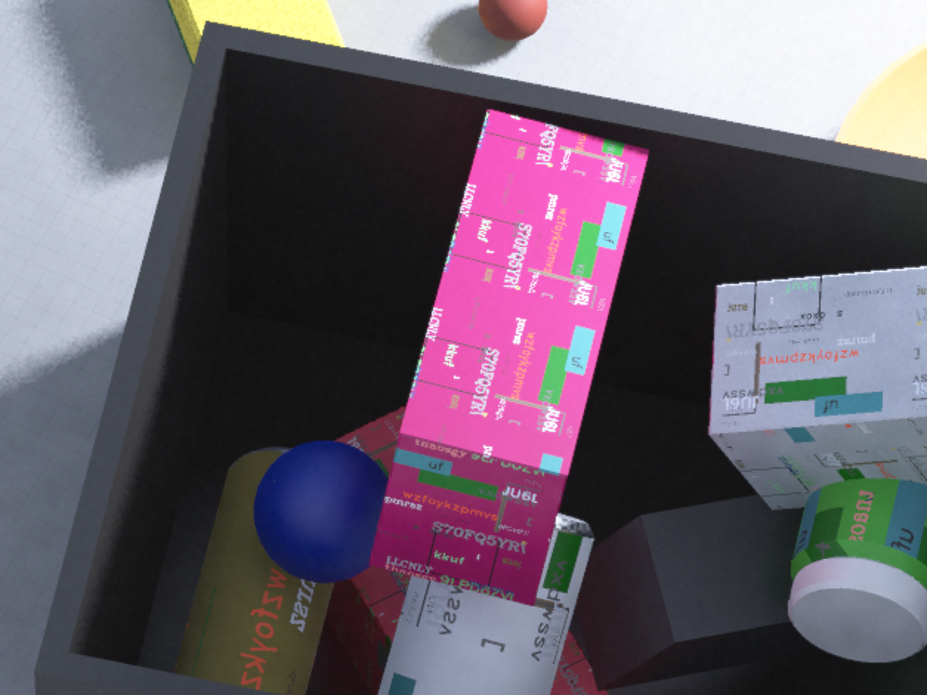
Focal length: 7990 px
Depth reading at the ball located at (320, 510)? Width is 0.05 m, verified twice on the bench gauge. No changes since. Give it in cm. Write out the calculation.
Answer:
True span = 5.0 cm (given)
Edge pixels: (256, 497), (378, 522)
Span in the image = sqrt((378 - 256)**2 + (522 - 497)**2) = 125 px
Distance from the camera = focal length * true span / span in the image = 7990 * 5.0 / 125 = 319.6 cm
